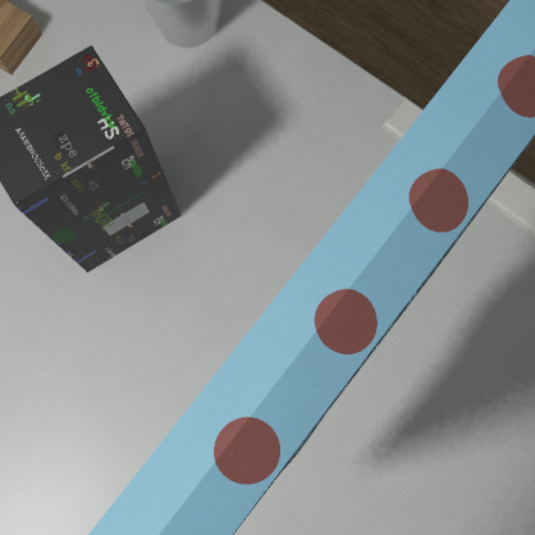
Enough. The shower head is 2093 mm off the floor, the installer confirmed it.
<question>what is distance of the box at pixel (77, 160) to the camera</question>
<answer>About 428 mm.</answer>
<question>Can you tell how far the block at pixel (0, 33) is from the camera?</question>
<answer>About 596 mm.</answer>
